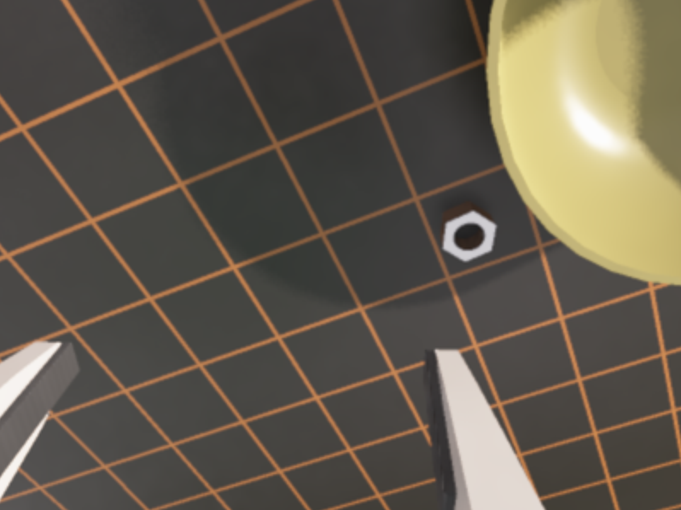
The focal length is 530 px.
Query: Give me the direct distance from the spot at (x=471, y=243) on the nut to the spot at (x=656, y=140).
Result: 3 inches
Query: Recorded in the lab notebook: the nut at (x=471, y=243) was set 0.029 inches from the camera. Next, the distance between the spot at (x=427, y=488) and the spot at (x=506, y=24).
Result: 9.7 inches
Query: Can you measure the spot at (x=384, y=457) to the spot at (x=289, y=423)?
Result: 2.2 inches
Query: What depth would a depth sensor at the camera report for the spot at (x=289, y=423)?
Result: 10.8 inches
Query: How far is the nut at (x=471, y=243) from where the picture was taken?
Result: I think there's been a mix-up: it looks like 8.3 inches, not 0.029 inches.
